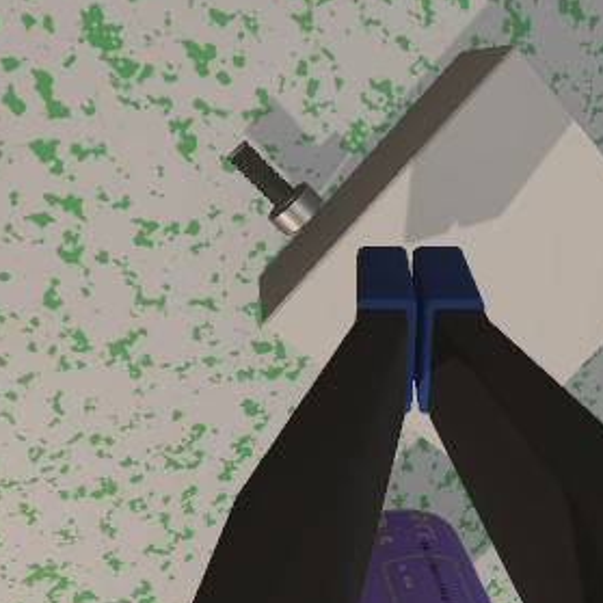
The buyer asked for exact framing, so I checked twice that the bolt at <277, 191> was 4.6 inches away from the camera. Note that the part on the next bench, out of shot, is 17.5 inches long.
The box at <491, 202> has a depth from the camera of 4.1 inches.
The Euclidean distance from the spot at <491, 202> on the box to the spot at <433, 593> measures 4.3 inches.
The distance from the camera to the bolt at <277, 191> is 4.6 inches.
